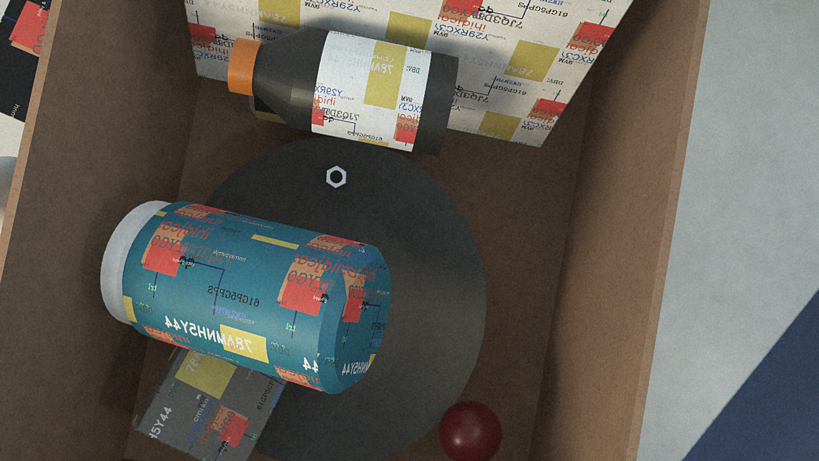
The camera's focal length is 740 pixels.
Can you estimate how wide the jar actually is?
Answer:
0.075 meters
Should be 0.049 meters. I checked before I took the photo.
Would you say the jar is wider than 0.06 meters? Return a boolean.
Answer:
false
